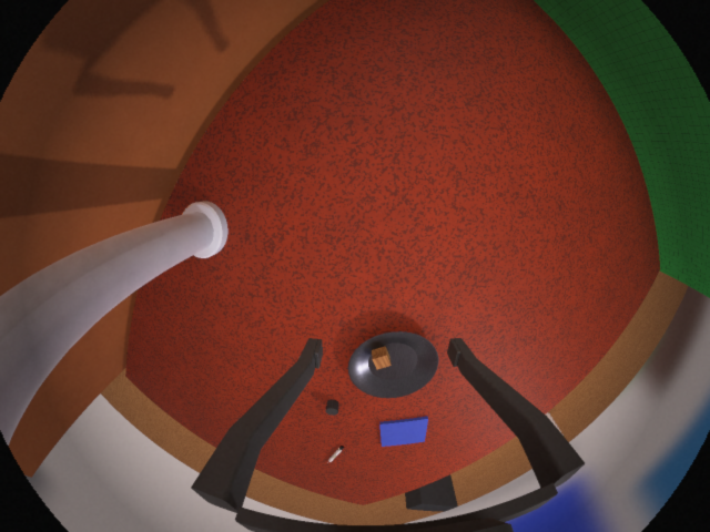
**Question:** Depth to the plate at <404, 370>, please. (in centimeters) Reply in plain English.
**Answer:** 41 cm or so.

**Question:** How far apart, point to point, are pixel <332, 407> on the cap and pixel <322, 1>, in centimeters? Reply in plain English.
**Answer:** It comes to 75 cm.

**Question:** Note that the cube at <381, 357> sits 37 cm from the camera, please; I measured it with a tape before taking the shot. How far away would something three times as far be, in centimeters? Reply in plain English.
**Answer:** It works out to 111 cm.

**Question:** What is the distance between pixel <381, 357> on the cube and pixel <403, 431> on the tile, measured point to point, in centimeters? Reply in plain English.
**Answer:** I get 27 cm.

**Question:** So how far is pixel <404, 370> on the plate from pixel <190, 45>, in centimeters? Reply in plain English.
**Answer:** I get 60 cm.

